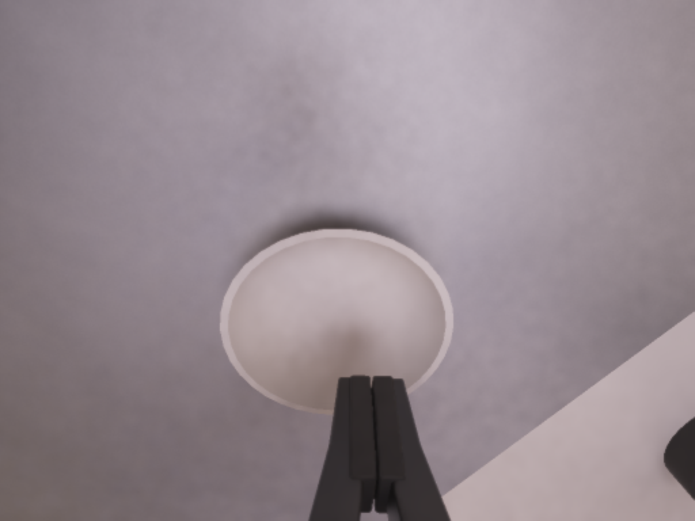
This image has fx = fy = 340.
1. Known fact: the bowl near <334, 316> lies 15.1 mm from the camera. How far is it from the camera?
That 15.1 mm doesn't fit this picture. I'd estimate 15.1 cm.
